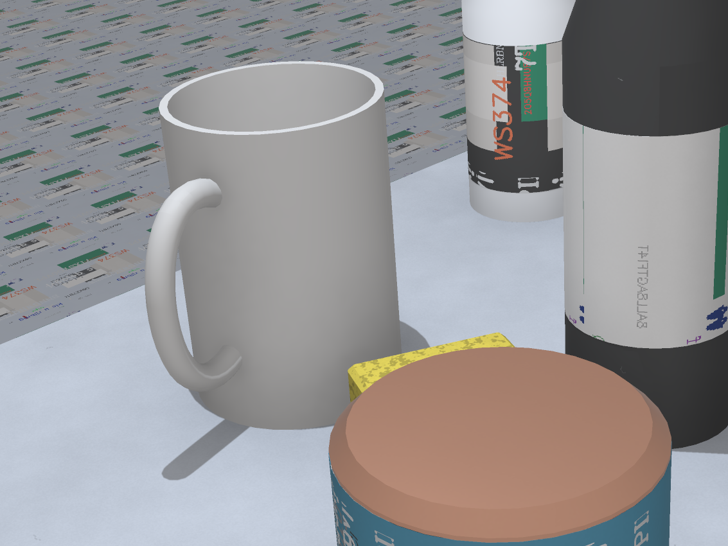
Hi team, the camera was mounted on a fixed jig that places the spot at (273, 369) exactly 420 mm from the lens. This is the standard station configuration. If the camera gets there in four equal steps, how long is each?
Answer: 105 mm
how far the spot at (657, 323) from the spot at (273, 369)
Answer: 113 mm
